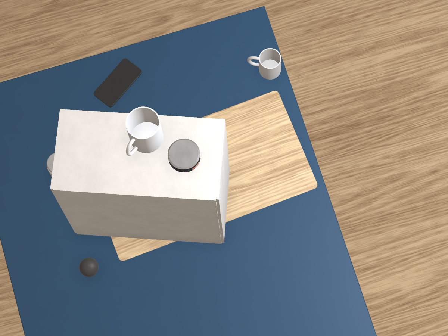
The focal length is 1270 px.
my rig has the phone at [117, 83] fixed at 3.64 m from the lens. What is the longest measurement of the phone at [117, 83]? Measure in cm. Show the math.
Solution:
Distance = 364.0 cm (your figure)
Edge pixels: (101, 101), (134, 64)
Size in pixels = sqrt((134 - 101)**2 + (101 - 64)**2) = 50 px
True size = distance * size in pixels / focal length = 364.0 * 50 / 1270 = 14.3 cm
